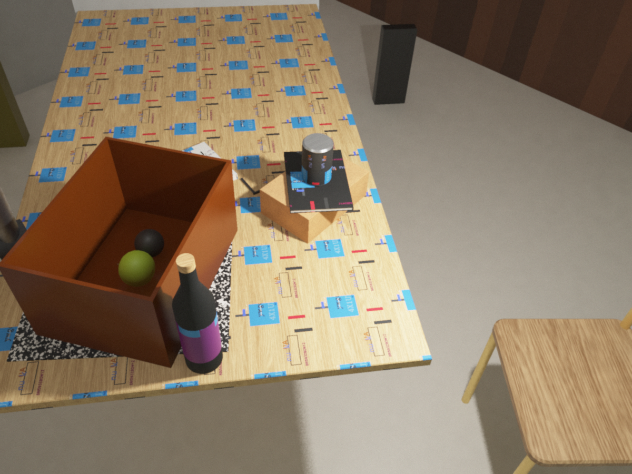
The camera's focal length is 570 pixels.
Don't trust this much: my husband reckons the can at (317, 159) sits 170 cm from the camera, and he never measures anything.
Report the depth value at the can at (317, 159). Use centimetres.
134.2 cm
